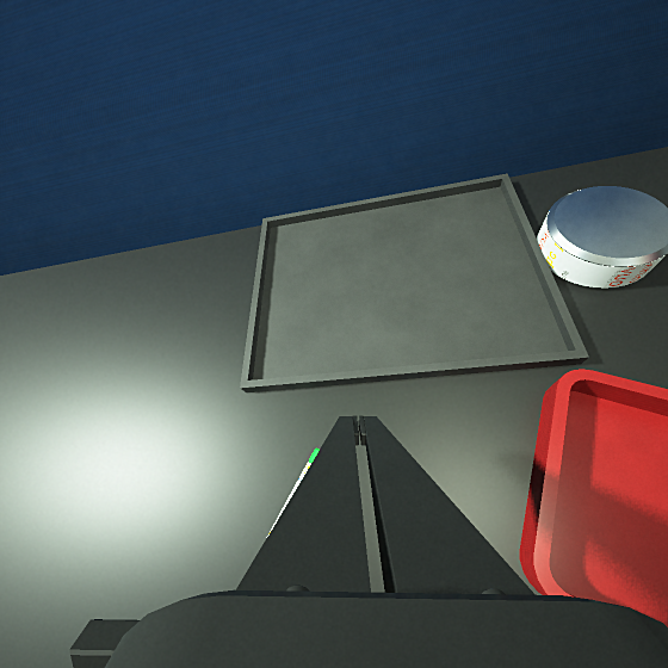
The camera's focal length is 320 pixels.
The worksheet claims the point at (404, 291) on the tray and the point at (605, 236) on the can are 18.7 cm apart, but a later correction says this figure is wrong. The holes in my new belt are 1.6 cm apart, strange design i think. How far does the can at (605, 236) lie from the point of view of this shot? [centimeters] 23.9 cm
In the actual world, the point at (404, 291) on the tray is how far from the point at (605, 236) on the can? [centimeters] 15.2 cm
